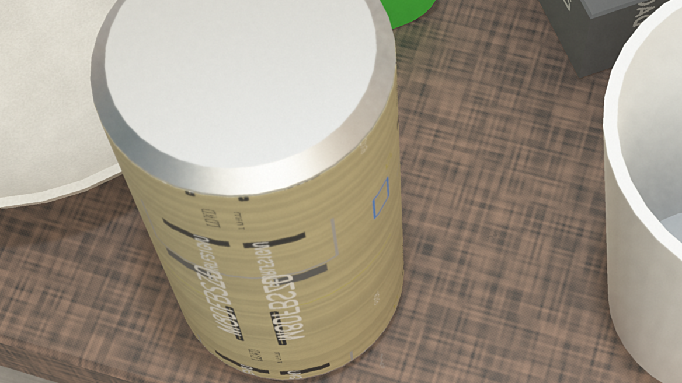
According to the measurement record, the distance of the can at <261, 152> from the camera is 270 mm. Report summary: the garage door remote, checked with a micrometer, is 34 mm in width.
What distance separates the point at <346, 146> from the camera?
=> Roughly 273 mm.
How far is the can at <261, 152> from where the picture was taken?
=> 270 mm.
